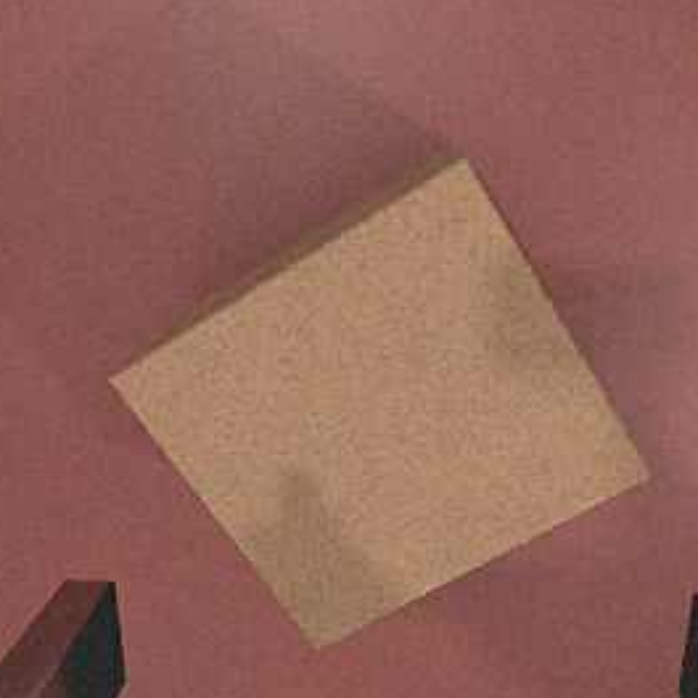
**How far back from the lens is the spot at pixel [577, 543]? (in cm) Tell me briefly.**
26.4 centimetres from the camera.

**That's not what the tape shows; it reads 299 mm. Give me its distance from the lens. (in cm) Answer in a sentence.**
The camera is 29.9 centimetres from the spot at pixel [577, 543].

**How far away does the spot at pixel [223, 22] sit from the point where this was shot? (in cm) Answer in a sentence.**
That's 24.7 centimetres.

